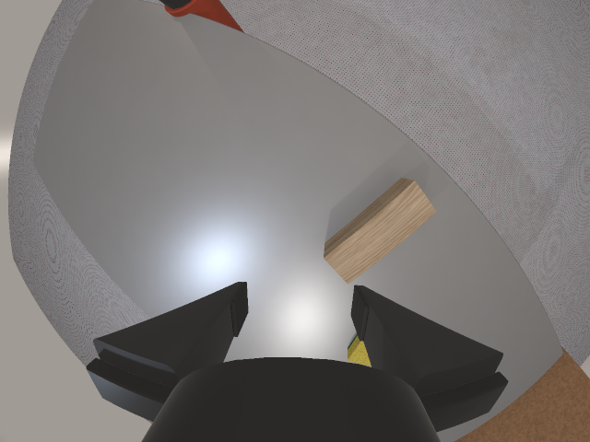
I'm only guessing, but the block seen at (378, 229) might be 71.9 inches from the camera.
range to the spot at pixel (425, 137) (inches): 36.9
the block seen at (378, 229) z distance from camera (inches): 10.6
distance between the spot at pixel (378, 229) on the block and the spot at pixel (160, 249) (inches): 15
